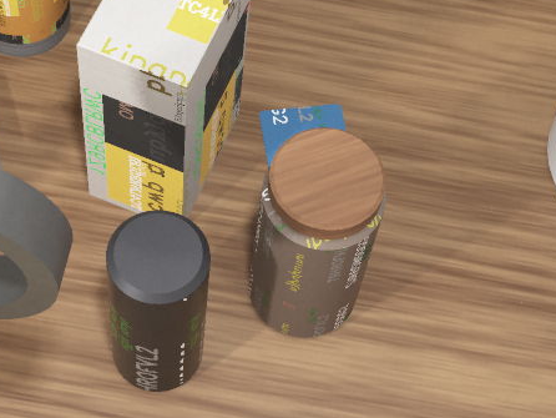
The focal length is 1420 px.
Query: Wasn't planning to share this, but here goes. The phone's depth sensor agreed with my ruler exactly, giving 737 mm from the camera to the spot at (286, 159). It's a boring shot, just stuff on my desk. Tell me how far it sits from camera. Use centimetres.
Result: 73.7 centimeters
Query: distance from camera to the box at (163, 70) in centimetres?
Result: 73.2 centimeters
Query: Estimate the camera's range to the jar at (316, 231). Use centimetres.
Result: 72.5 centimeters
